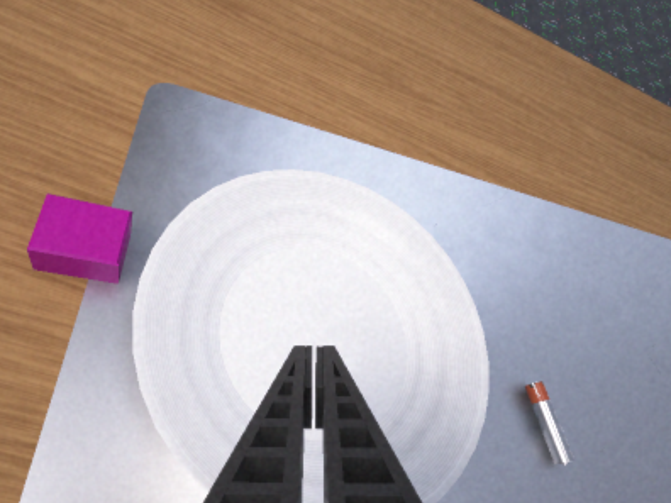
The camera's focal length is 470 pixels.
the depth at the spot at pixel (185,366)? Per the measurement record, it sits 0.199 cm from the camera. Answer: 0.199 cm can't be right. It looks like about 0.199 meters.
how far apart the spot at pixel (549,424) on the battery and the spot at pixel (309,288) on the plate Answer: Around 0.156 meters
